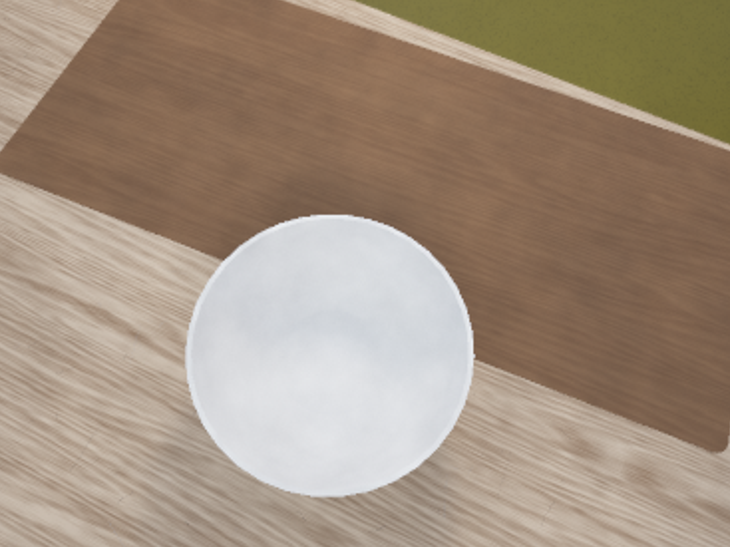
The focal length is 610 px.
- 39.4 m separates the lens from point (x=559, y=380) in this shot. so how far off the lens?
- That 39.4 m doesn't fit this picture. I'd estimate 39.4 centimeters.
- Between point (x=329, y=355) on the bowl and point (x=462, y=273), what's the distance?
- 10.8 centimeters
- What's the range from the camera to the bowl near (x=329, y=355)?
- 38.9 centimeters
